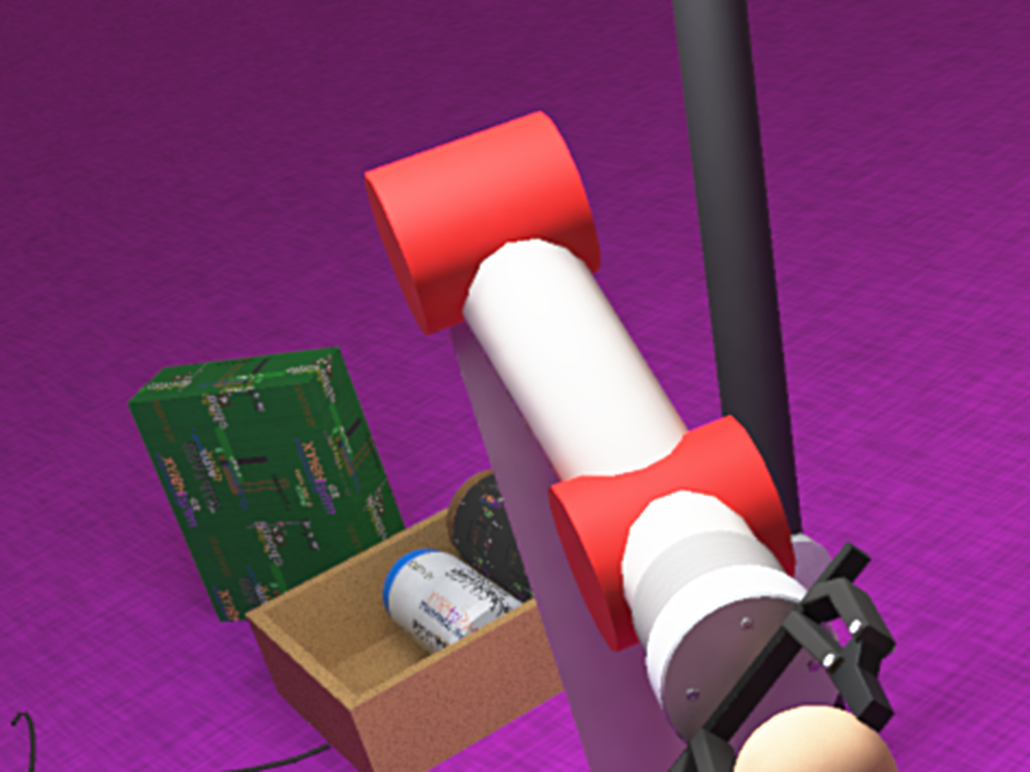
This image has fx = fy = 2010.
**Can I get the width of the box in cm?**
Approximately 18 cm

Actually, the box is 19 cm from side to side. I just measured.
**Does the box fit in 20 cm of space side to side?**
Yes

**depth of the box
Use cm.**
Approximately 171 cm

